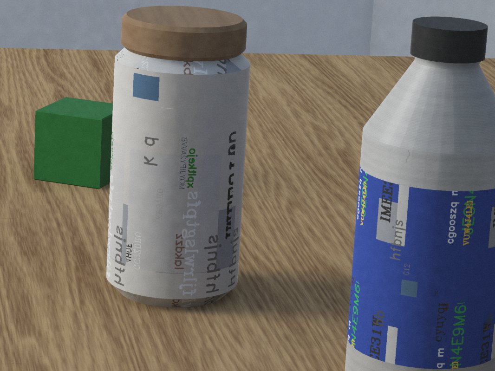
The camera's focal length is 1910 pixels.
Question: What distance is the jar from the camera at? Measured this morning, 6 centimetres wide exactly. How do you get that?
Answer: Physical size = 6.0 cm, as given
Edge pixels: (111, 154), (244, 159)
Size in the image = sqrt((244 - 111)**2 + (159 - 154)**2) = 133 px
Distance = focal length * physical size / size in the image = 1910 * 6.0 / 133 = 86.2 cm
